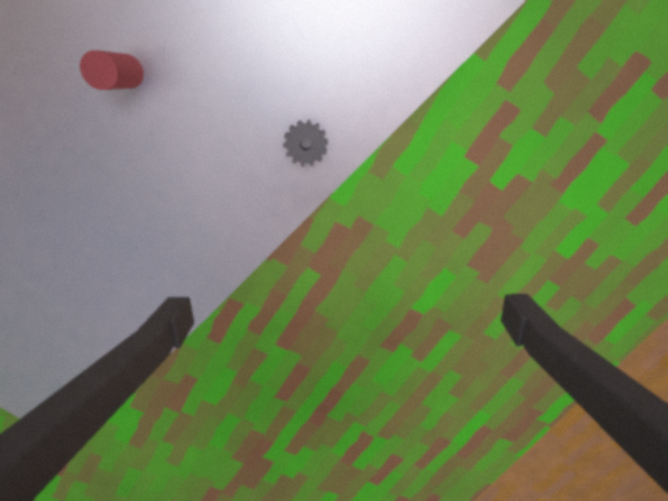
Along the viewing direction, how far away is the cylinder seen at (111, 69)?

The cylinder seen at (111, 69) sits about 238 millimetres away.

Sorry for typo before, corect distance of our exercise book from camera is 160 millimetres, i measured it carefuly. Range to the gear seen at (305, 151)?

Roughly 282 millimetres.

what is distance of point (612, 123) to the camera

I'd say 290 millimetres.

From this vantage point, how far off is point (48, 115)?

That's 282 millimetres.

